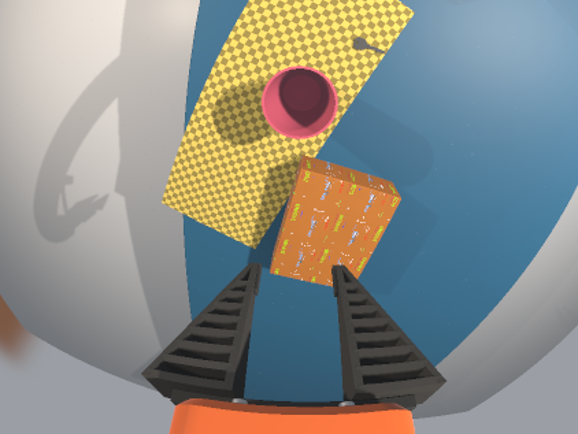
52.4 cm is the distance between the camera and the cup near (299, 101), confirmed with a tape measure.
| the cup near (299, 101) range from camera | 52.4 cm. |
